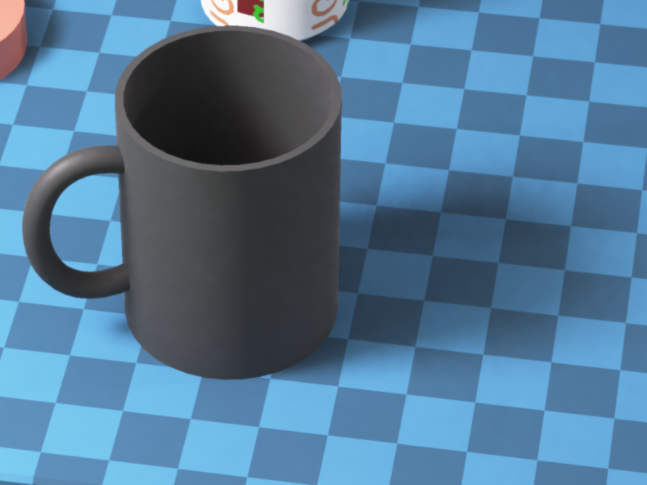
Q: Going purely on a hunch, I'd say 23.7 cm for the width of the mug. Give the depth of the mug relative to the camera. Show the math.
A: Physical span ≈ 11.0 cm
Edges: (27, 198), (340, 204)
Apparent span = √((340 − 27)² + (204 − 198)²) = 313 px
Focal length ≈ 3110 px
Distance from the camera = focal length × physical span ÷ apparent span = 3110 × 11.0 ÷ 313 = 109.3 cm
